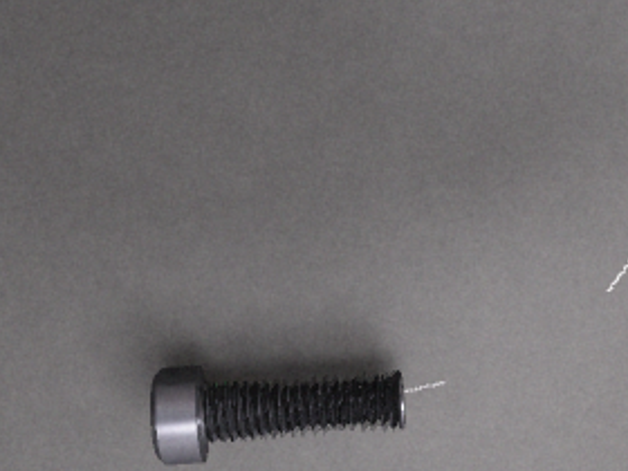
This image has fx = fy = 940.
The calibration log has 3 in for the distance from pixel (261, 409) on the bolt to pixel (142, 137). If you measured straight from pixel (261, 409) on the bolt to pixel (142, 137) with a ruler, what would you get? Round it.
3 in
